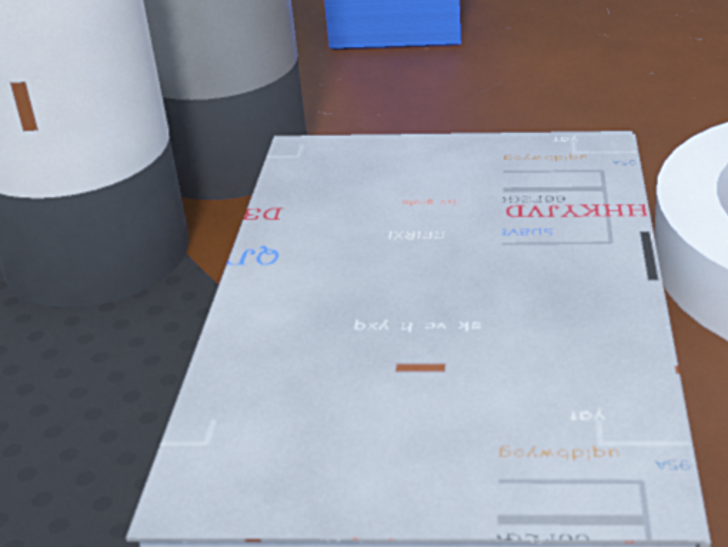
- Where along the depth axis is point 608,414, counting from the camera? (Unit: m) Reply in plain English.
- The camera depth at point 608,414 is 0.262 m.
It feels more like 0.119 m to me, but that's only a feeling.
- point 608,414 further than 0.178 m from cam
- Yes.
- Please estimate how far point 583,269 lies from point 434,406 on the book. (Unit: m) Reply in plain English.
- The direct distance between point 434,406 on the book and point 583,269 works out to 0.066 m.
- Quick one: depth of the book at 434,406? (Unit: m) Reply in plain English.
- The book at 434,406 sits 0.27 m from the camera.
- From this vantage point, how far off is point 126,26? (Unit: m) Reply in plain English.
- Point 126,26 sits 0.335 m from the camera.
